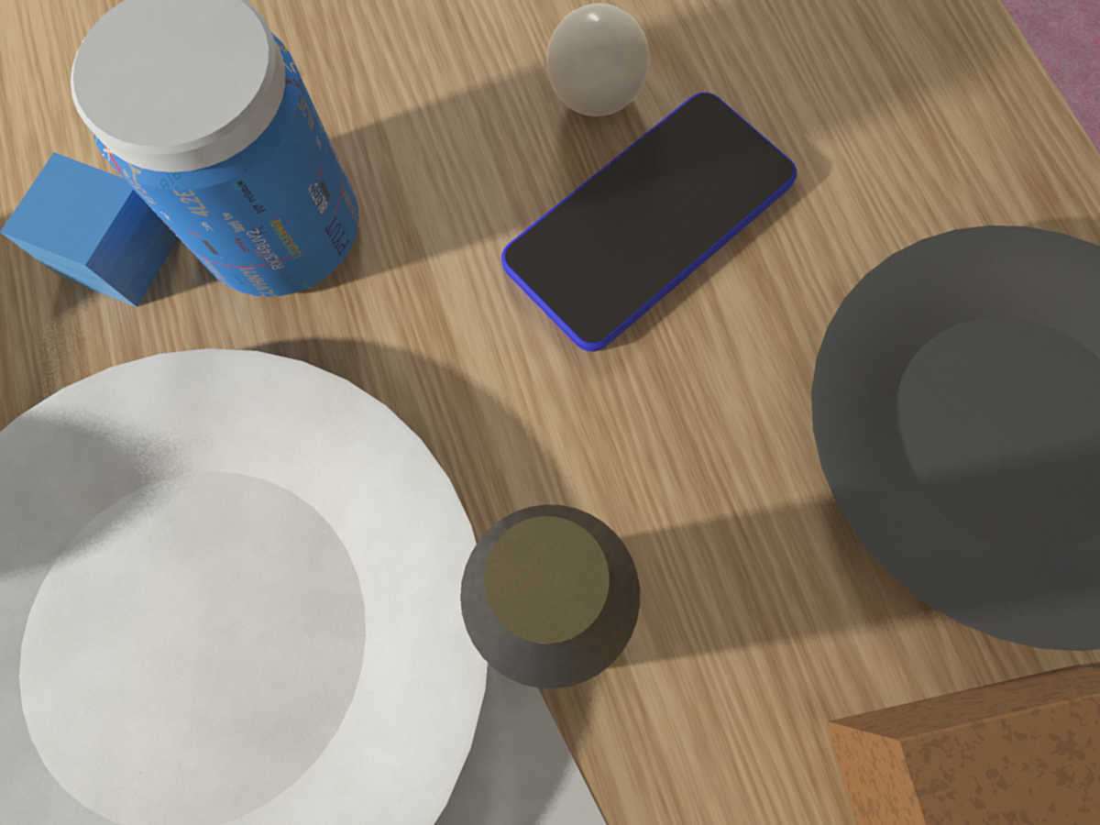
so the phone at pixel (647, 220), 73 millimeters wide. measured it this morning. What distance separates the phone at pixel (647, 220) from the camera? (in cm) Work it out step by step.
True size = 7.3 cm (from the question)
Edges: (605, 166), (694, 269)
Size in pixels = sqrt((694 - 605)^2 + (269 - 166)^2) = 136 px
Focal length ≈ 800 px
Distance from the camera = focal length * true size / size in pixels = 800 * 7.3 / 136 = 42.9 cm
